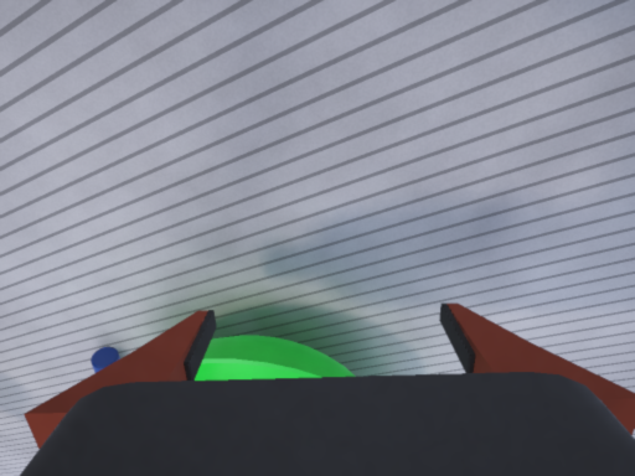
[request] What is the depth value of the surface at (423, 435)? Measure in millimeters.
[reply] 67 millimetres.
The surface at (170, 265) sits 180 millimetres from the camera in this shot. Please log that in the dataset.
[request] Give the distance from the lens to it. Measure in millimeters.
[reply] 180 millimetres.
